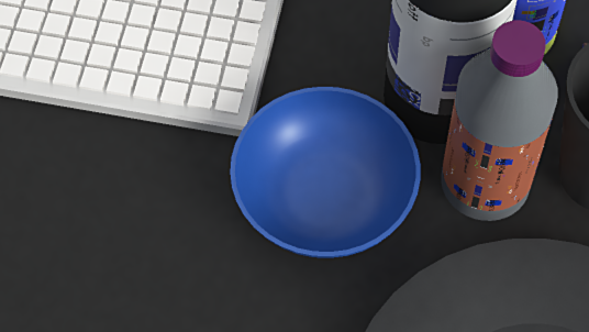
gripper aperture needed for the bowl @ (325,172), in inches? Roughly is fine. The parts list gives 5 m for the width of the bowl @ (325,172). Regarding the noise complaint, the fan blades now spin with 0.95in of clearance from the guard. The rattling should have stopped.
It looks closer to 5in, so I'd double-check that 5 m.

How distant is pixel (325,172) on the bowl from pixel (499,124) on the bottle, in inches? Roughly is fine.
Close to 6in.

